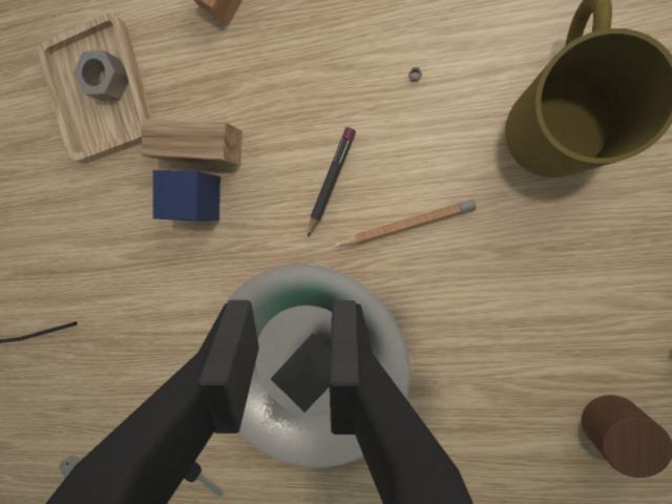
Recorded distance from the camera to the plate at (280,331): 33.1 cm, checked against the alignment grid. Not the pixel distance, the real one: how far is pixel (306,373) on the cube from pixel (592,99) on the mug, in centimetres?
28.1
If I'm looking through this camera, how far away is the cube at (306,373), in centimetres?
29.1
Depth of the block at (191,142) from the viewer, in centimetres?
30.3
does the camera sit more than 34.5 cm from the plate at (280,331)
no
